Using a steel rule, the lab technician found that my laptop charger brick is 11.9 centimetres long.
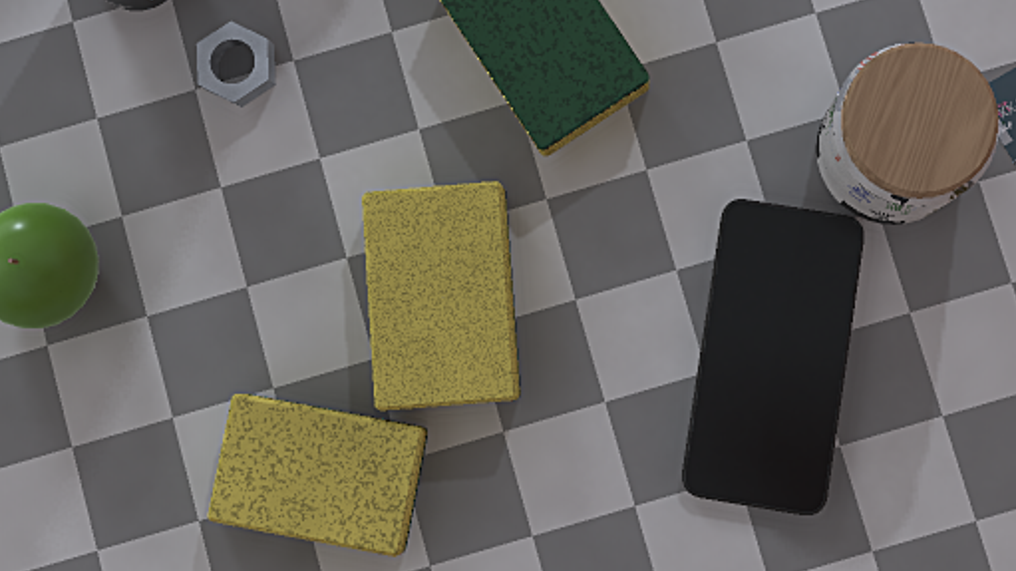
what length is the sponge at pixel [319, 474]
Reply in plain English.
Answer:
10.4 centimetres end to end.
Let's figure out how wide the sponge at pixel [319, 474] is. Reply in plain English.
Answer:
About 6.6 centimetres across.
